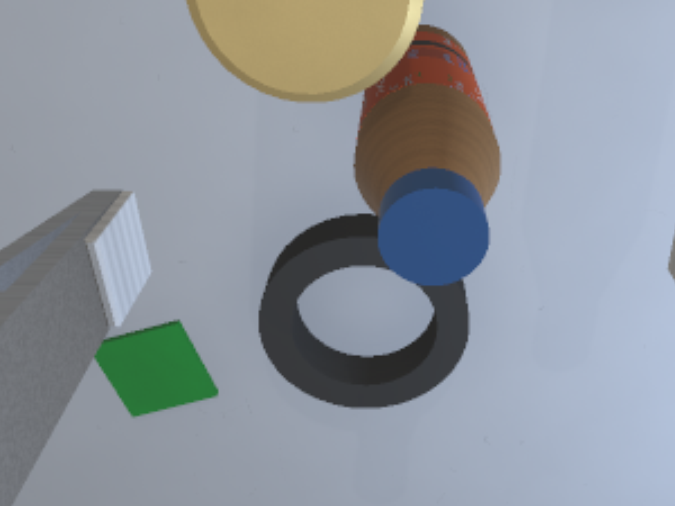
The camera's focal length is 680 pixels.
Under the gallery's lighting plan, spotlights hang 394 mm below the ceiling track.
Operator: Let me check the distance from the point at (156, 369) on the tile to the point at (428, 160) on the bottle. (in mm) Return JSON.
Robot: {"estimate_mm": 270}
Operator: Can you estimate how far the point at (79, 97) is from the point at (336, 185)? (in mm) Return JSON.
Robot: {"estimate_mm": 128}
